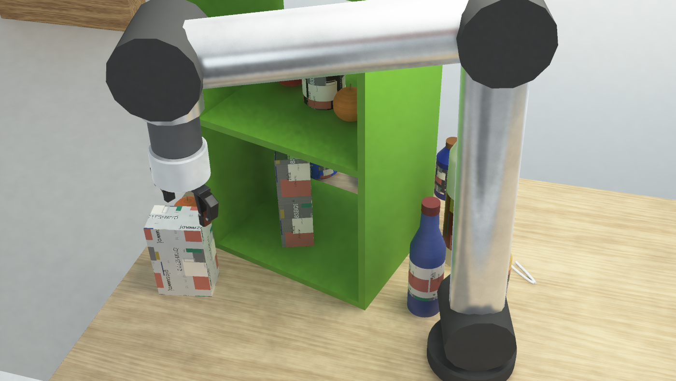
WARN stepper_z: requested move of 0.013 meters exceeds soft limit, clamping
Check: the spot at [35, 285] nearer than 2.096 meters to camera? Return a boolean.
False
